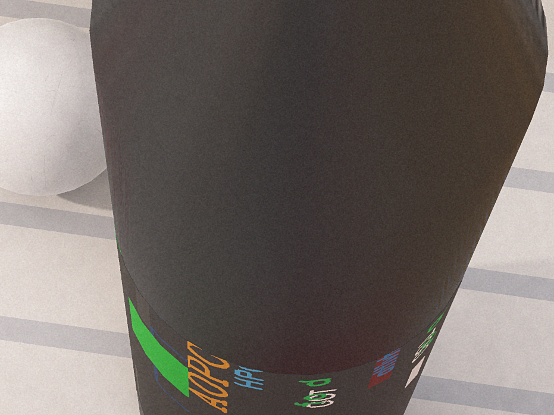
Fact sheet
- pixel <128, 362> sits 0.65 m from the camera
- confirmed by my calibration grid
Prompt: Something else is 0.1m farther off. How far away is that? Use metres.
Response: That would be 0.75m.

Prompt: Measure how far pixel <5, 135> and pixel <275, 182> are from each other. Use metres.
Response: It comes to 0.318m.

